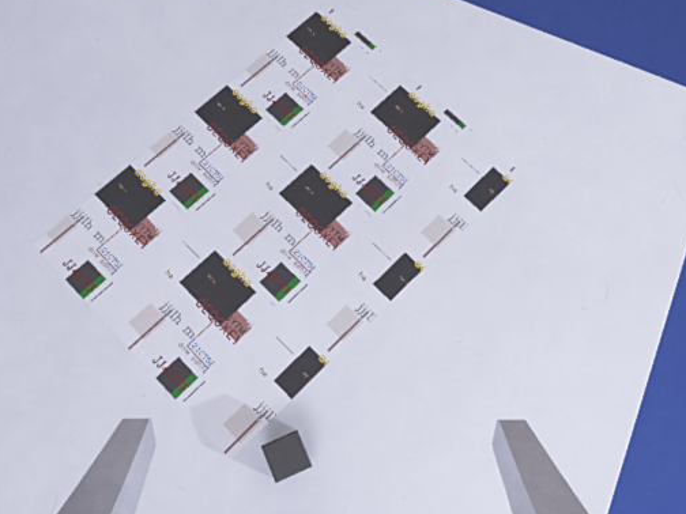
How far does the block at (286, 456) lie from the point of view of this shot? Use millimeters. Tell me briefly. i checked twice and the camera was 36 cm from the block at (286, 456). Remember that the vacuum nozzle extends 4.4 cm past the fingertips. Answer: The block at (286, 456) has a depth from the camera of 360 millimetres.
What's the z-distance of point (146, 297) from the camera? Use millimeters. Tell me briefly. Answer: Point (146, 297) sits 410 millimetres from the camera.
